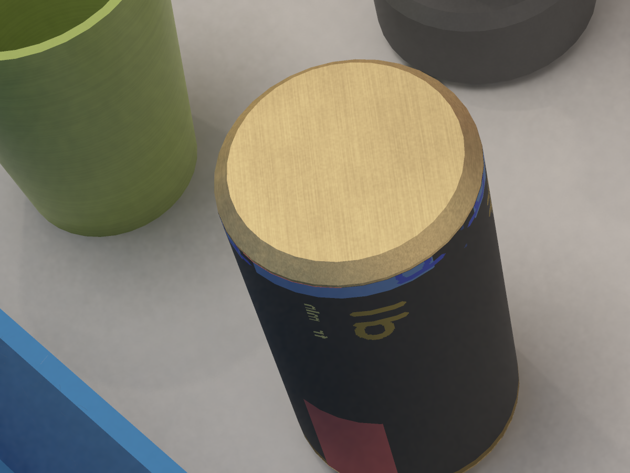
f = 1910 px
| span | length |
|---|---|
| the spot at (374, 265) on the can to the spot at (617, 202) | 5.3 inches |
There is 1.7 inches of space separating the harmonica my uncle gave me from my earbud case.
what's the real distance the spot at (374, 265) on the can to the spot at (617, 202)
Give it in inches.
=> I get 5.3 inches.
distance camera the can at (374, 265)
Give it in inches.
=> 14.5 inches from the camera.
